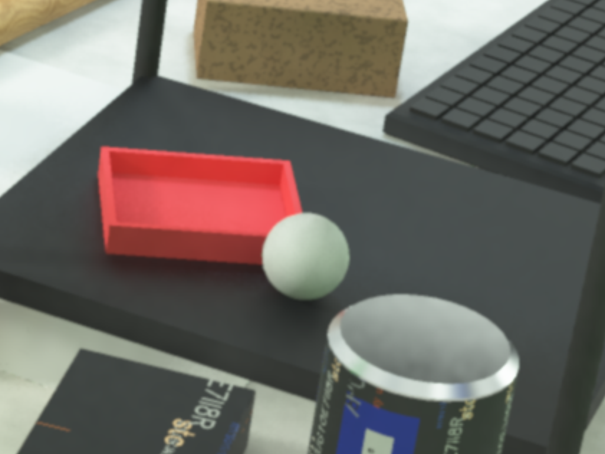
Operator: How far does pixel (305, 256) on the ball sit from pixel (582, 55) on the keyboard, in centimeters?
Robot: I'd say 37.3cm.
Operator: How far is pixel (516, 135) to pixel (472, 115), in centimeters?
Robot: roughly 2.9cm
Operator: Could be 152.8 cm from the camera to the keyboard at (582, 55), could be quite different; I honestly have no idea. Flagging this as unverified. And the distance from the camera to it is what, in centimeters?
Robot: Estimated at 151.7cm.
